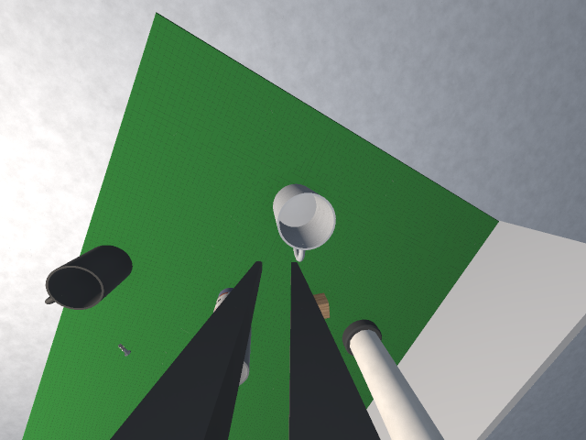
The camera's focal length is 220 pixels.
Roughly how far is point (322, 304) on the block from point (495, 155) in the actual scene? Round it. Approx. 154 cm.
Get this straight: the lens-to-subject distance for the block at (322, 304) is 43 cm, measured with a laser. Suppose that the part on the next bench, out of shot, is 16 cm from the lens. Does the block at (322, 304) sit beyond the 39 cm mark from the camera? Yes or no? Yes.
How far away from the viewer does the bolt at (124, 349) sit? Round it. Approx. 43 cm.
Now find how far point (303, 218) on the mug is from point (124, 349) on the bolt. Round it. Approx. 43 cm.
